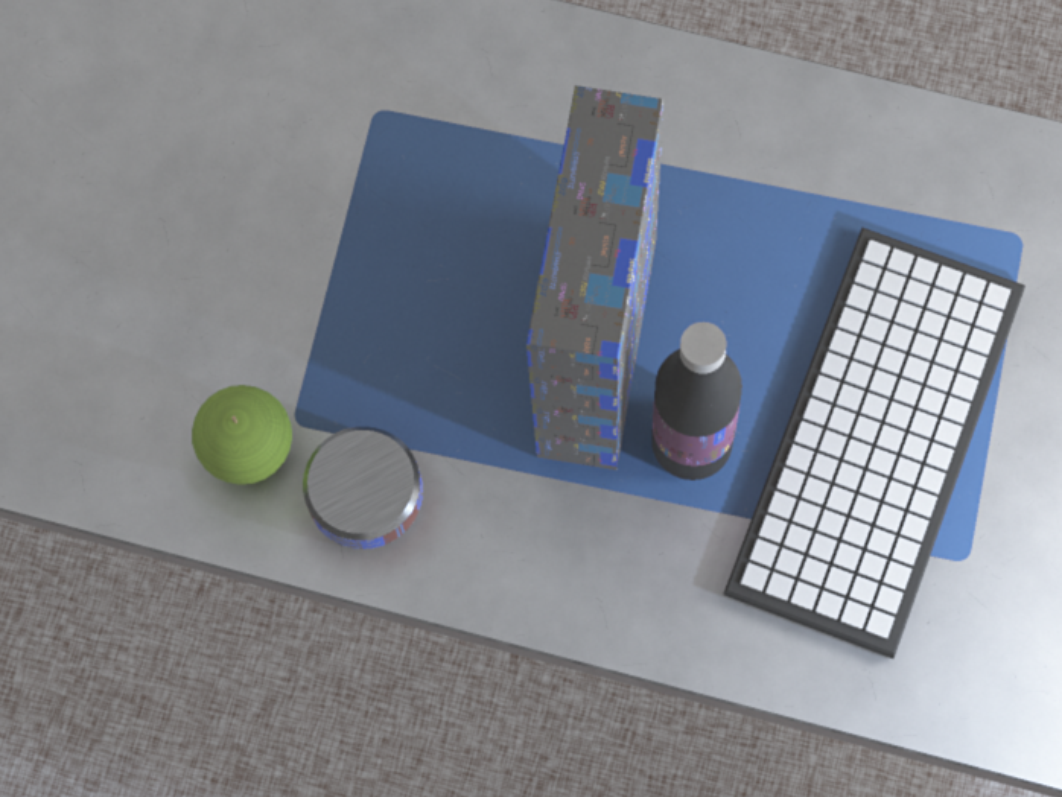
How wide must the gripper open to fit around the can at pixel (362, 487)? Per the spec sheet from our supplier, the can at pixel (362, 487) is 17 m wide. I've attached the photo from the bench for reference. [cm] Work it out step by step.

17 m can't be right, so I'll go by the picture.
Depth ≈ 185.0 cm
Endpoints: (306, 501), (418, 473)
Size in pixels = √((418 − 306)² + (501 − 473)²) = 115 px
Focal length ≈ 2570 px
Actual size = depth × size in pixels ÷ focal length = 185.0 × 115 ÷ 2570 = 8.3 cm
